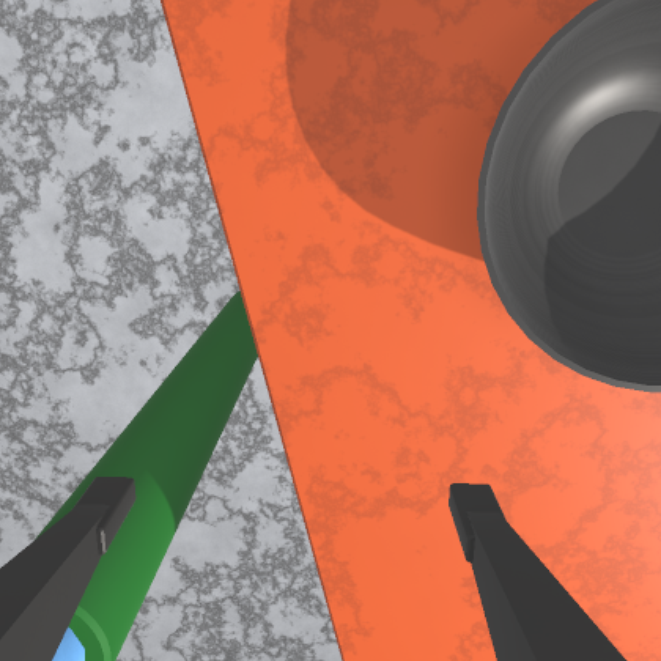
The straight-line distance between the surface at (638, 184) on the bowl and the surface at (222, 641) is 132.9 centimeters.
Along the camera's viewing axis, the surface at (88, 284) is 106.5 centimeters out.
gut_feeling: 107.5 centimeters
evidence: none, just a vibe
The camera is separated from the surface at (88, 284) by 106.5 centimeters.
